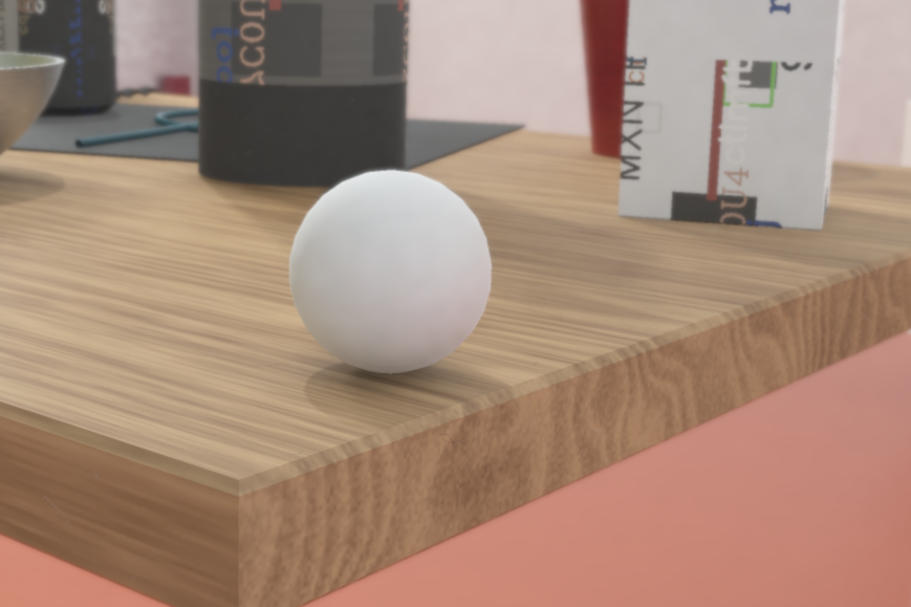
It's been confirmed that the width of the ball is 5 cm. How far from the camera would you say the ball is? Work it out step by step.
Actual size ≈ 5.0 cm, as given
Edge pixels: (289, 271), (491, 271)
Size in pixels = 491 - 289 = 202 px
Focal length ≈ 1470 px
Depth = focal length · actual size / size in pixels = 1470 · 5.0 / 202 = 36.4 cm
